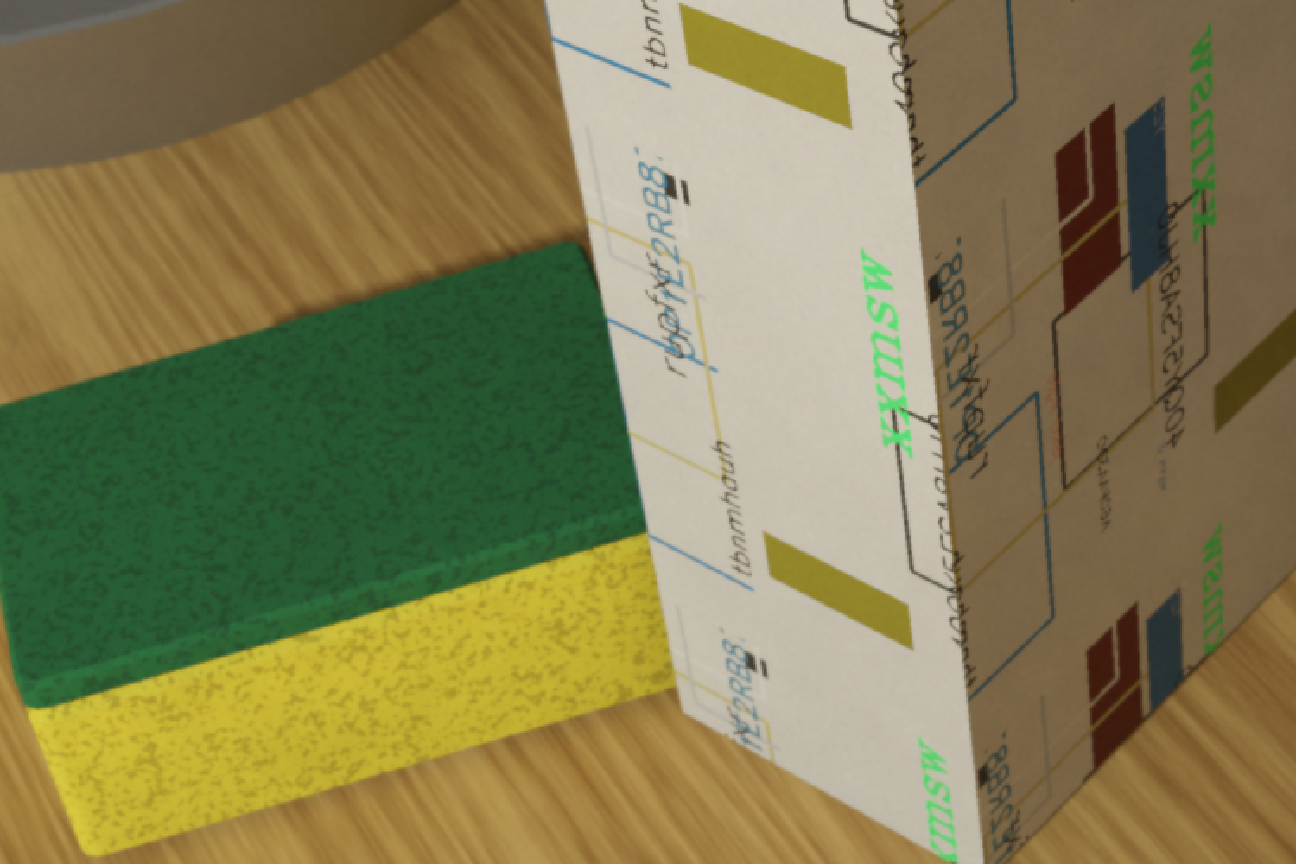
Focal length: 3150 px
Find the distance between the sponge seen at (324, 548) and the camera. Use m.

Roughly 0.46 m.

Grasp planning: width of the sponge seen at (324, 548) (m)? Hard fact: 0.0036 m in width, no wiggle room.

Roughly 0.09 m. The 0.0036 m figure must have the wrong number or unit.

